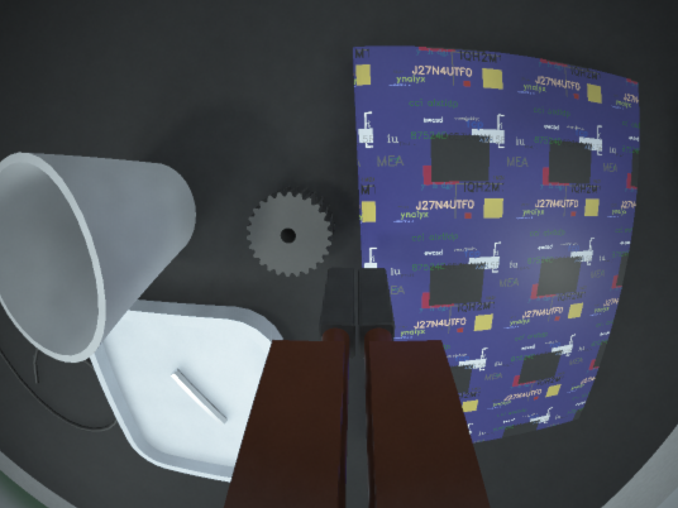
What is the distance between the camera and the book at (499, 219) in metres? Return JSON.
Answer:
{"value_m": 0.145}
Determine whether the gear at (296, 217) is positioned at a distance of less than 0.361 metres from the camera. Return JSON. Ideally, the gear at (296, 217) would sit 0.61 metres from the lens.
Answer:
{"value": true}
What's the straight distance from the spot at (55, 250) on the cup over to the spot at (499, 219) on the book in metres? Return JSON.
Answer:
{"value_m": 0.21}
